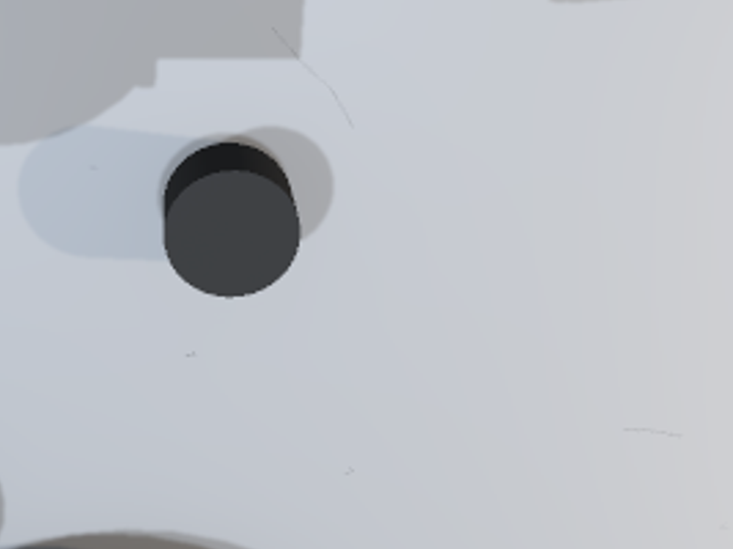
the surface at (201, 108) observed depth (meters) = 0.275
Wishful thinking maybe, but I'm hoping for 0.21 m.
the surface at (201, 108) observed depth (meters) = 0.275
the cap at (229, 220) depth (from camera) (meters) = 0.268
